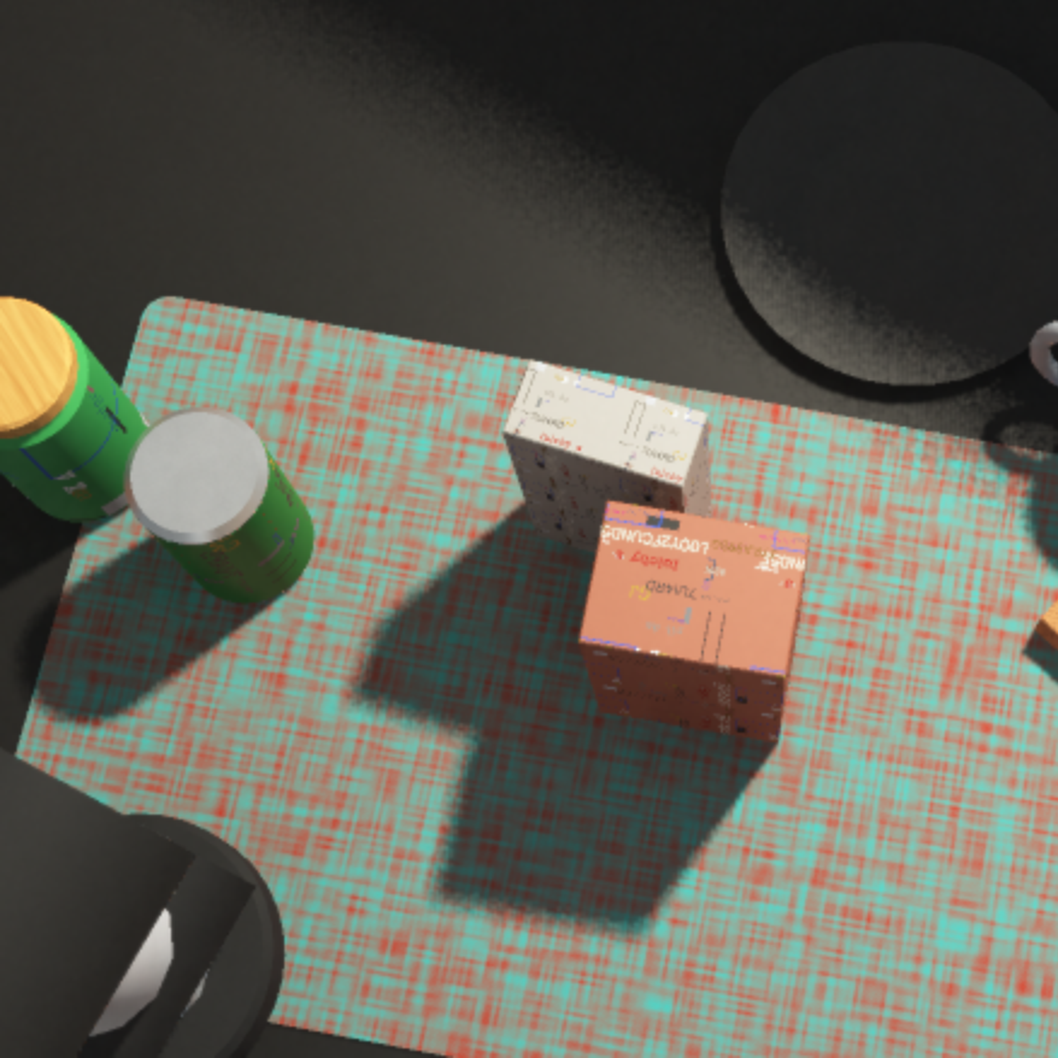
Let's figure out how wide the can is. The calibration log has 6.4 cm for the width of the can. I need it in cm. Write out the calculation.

Physical size ~ 6.4 cm (as stated)
So the width is 6.4 cm.
